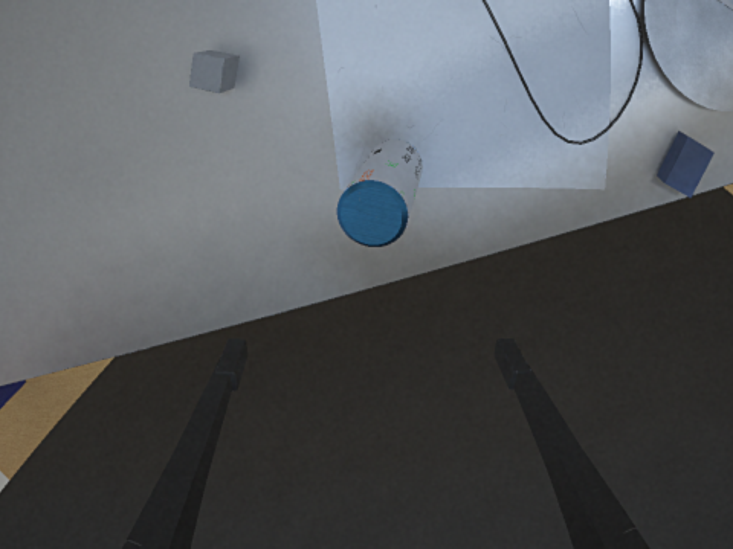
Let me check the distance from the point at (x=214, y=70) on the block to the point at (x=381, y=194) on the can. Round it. Somewhere around 22 cm.
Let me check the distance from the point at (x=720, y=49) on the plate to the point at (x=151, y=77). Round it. That's roughly 58 cm.
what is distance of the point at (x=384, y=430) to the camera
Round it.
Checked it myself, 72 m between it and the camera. About 72 cm, going by the photo. Is 72 m a typo?
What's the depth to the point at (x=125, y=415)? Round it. Somewhere near 111 cm.
